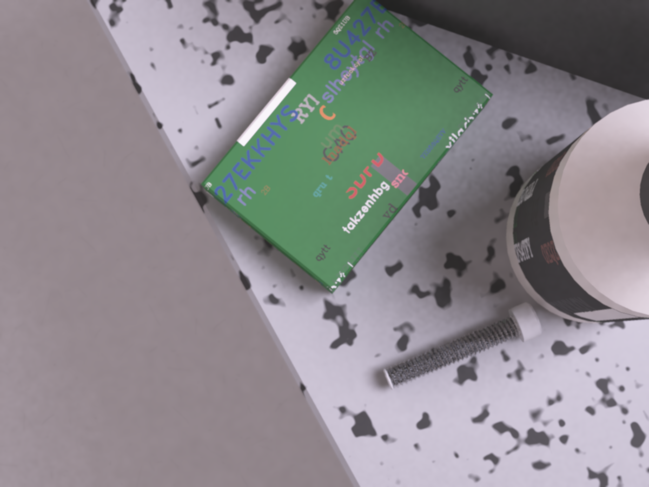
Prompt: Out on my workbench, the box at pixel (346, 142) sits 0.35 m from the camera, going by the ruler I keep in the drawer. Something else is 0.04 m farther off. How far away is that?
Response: 0.39 m

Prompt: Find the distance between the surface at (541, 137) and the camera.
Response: approx. 0.37 m

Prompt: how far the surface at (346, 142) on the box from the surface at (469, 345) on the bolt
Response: approx. 0.073 m

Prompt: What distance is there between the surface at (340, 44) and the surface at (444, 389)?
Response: approx. 0.112 m

